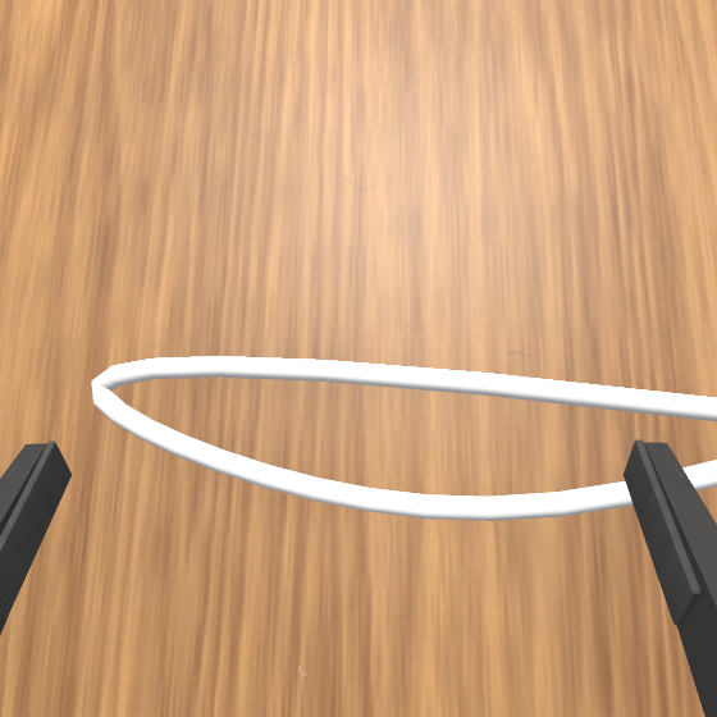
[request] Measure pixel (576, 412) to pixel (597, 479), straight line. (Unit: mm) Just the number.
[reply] 14
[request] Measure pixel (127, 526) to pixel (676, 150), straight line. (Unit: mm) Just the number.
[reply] 152
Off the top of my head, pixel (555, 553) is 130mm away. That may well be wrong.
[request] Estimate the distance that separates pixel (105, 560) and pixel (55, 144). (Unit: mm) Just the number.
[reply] 109
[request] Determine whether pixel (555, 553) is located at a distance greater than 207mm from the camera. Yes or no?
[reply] No.
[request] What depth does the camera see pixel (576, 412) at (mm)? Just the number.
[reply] 142
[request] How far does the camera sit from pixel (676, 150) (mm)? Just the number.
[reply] 154
